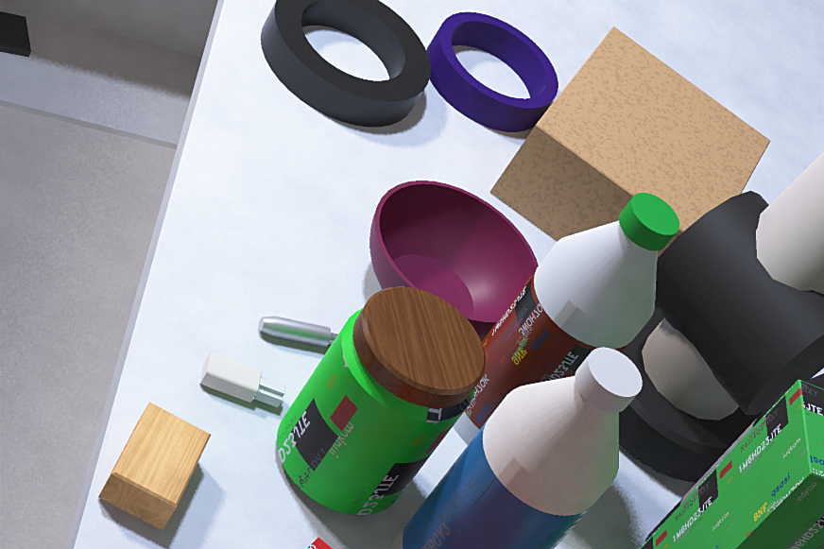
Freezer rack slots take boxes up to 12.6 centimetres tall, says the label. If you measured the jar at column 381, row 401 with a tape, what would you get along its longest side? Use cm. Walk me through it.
Depth ≈ 98.3 cm
Opposite edges: (316, 500), (448, 302)
Apparent size = √((448 - 316)² + (500 - 302)²) = 238 px
Focal length ≈ 1870 px
True size = depth × apparent size / focal length = 98.3 × 238 / 1870 = 12.5 cm
